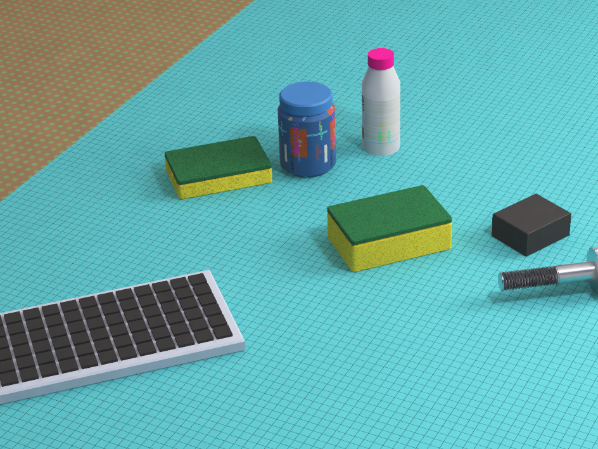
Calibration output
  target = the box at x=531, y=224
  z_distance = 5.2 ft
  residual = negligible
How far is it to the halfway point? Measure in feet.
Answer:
That comes to 2.6 ft.
